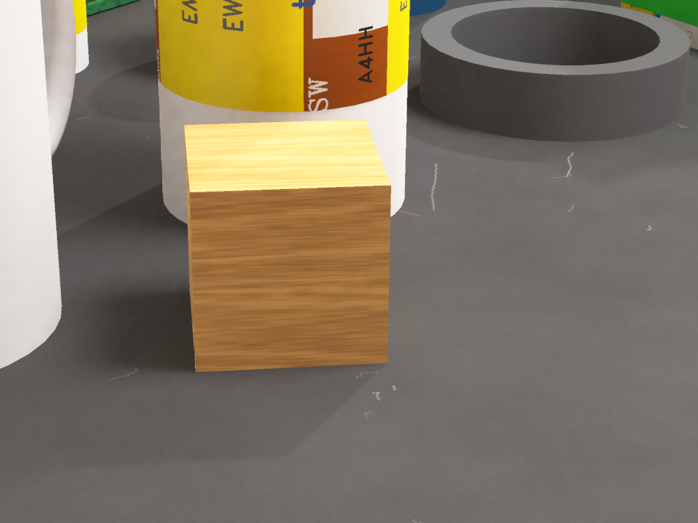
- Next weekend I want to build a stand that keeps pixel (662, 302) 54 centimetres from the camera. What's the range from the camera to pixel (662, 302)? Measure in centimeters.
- Maybe 43.7 cm.
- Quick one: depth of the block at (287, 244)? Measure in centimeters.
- Approximately 38.7 cm.
